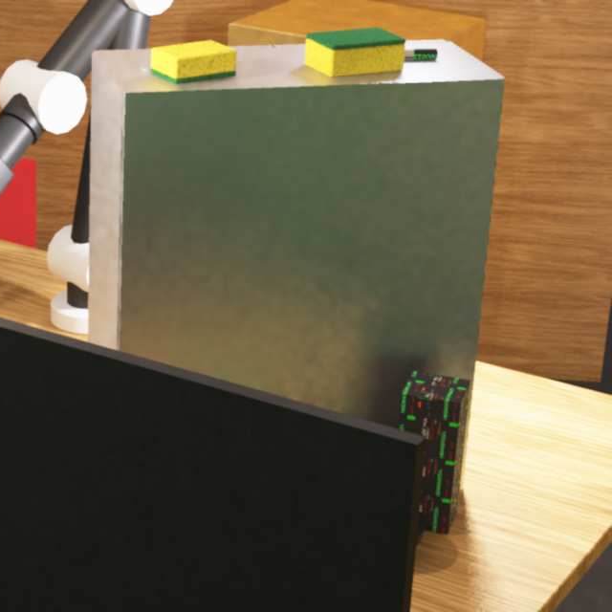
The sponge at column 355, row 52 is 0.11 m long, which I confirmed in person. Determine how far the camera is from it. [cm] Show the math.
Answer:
True size ≈ 11.0 cm (from the question)
Endpoints: (305, 56), (404, 47)
Size in pixels = sqrt((404 - 305)^2 + (56 - 47)^2) = 99 px
Focal length ≈ 1850 px
Depth = focal length * true size / size in pixels = 1850 * 11.0 / 99 = 205.6 cm
